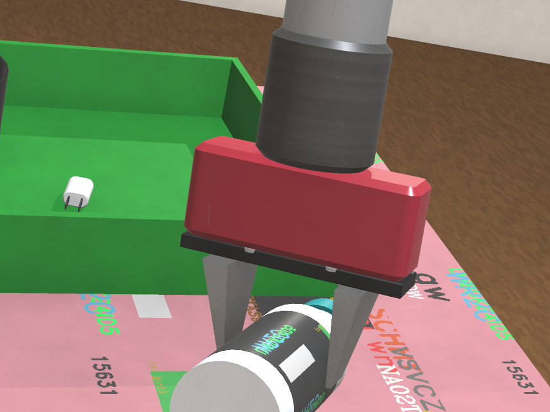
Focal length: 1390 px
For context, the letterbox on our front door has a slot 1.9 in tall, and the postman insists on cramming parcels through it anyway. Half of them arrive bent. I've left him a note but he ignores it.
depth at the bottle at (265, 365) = 20 in
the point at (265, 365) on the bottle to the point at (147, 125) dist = 42 in
